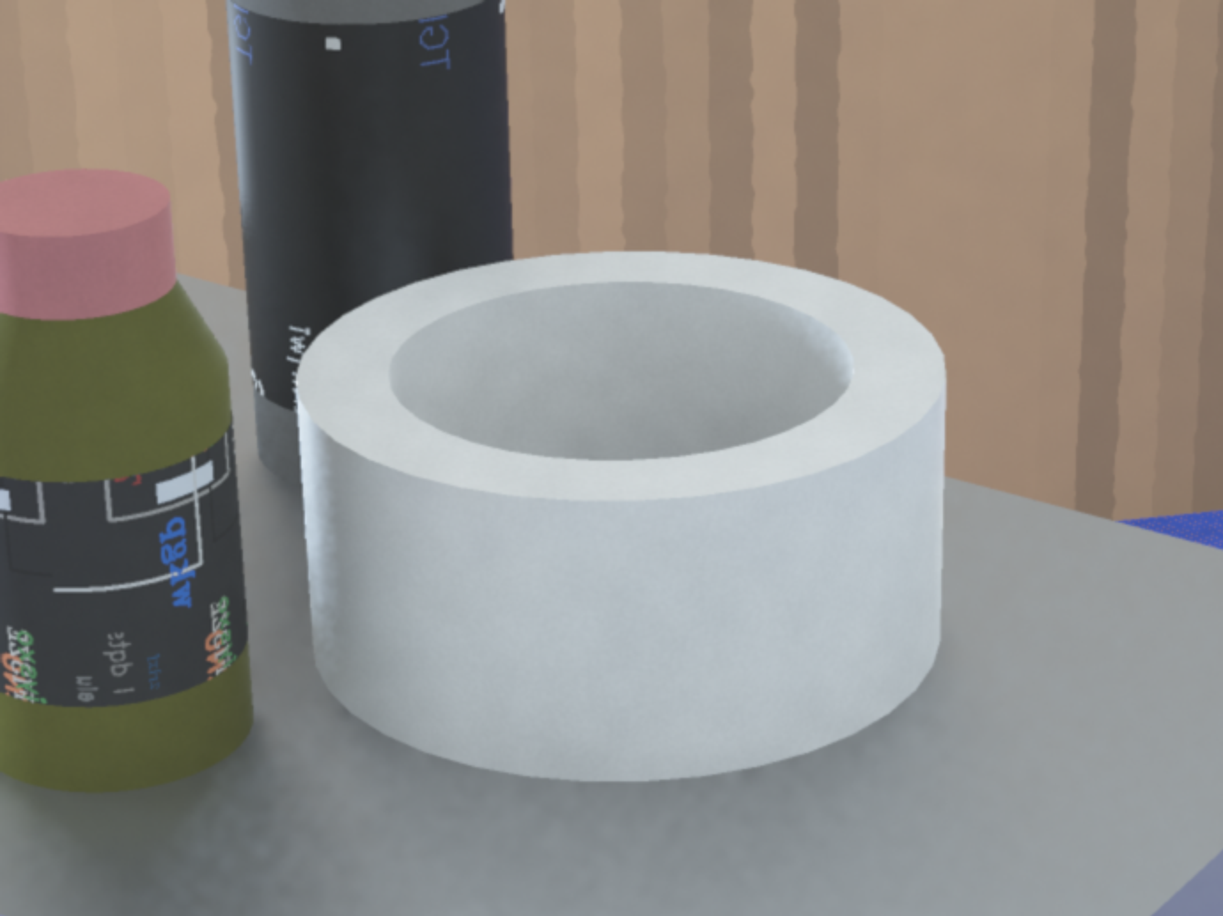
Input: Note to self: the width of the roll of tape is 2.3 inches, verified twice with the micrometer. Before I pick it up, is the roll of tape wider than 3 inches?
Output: No.
